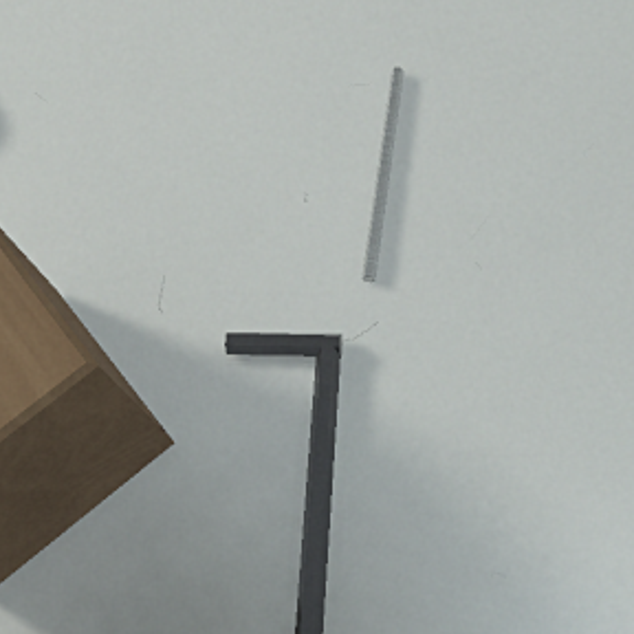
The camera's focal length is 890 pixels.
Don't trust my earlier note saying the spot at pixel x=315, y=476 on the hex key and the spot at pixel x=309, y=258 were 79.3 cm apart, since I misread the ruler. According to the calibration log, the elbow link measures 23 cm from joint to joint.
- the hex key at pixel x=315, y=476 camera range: 17.8 cm
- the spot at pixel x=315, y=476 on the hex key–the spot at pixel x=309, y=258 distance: 5.2 cm
